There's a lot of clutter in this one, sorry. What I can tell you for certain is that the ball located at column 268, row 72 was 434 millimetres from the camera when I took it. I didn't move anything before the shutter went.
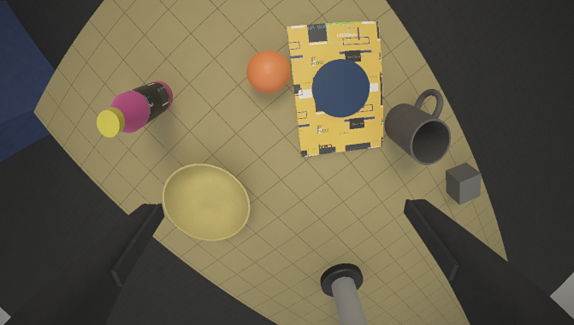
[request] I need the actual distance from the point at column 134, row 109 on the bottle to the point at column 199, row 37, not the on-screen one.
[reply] 196 millimetres
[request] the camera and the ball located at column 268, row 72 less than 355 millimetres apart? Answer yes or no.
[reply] no
